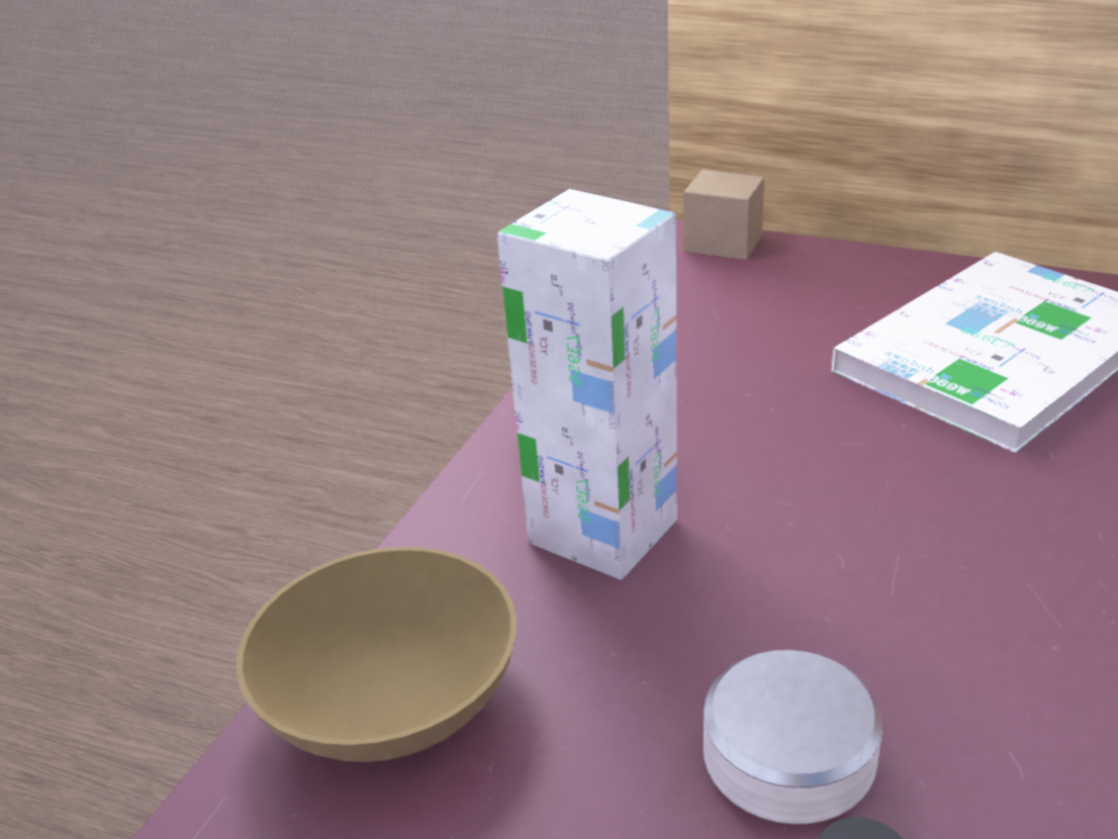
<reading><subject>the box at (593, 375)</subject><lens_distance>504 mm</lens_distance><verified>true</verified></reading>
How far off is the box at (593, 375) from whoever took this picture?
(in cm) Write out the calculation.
Depth ≈ 50.4 cm (given)
So the depth is 50.4 cm.
